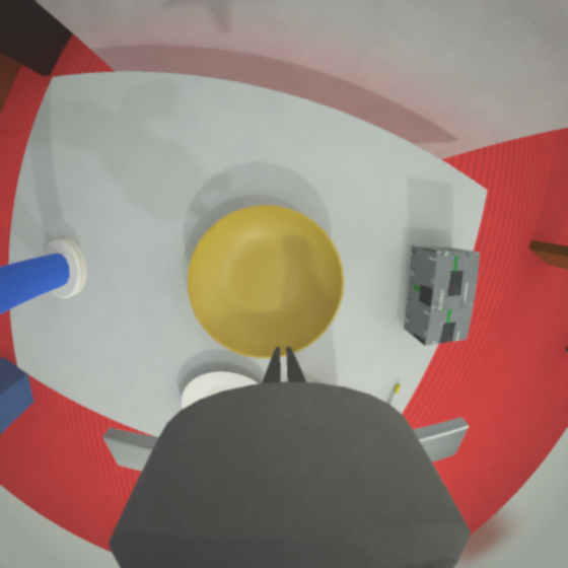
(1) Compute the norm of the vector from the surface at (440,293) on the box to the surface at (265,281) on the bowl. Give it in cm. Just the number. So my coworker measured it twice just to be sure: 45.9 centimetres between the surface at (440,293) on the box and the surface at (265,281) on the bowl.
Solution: 45.9
